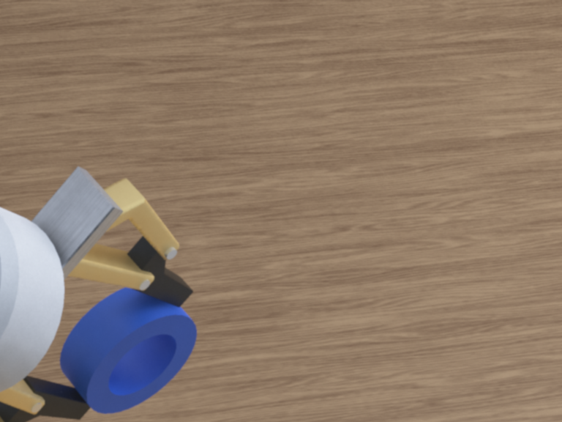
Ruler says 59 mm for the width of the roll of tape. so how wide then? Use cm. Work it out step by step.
Real span = 5.9 cm (given)
No estimate is needed, so the answer is 5.9 cm.
